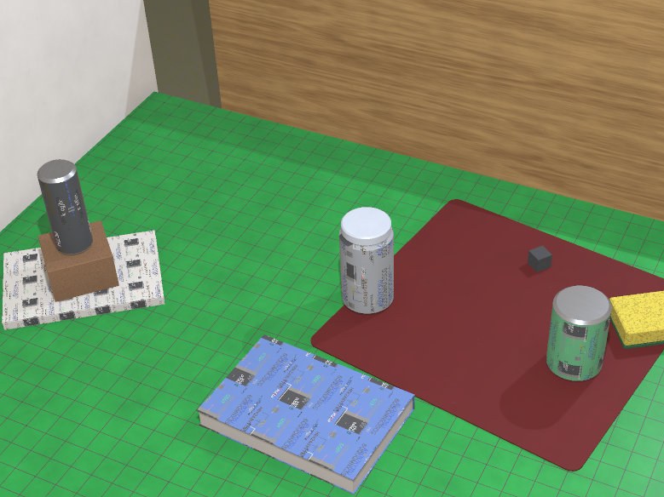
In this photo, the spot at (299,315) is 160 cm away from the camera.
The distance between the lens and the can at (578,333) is 142 cm.
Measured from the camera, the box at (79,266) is 160 cm away.
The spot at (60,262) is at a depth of 160 cm.
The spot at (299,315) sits 160 cm from the camera.
